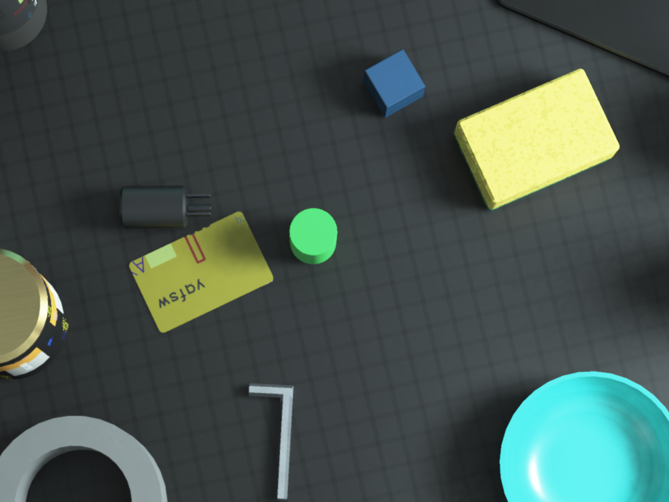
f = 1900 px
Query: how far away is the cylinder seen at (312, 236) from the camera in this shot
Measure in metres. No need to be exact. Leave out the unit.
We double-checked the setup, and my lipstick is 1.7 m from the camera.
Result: 1.3
